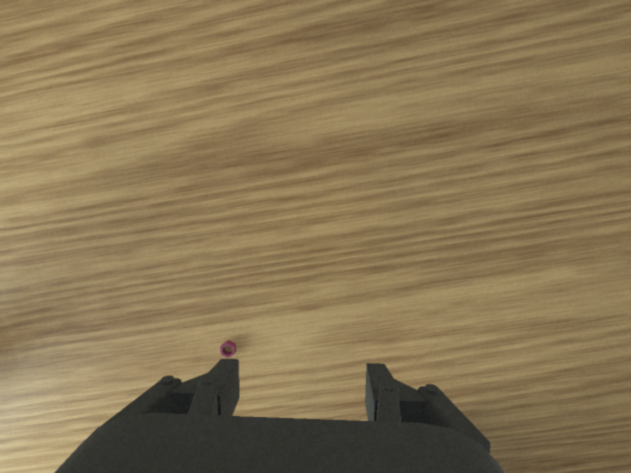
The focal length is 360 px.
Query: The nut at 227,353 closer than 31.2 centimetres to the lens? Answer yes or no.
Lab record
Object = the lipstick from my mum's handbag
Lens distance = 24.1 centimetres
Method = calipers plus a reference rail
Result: Yes
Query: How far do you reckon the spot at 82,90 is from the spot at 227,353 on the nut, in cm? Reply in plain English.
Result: It's about 19.4 centimetres.
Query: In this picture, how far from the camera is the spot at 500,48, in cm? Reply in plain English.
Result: It's 21.1 centimetres away.
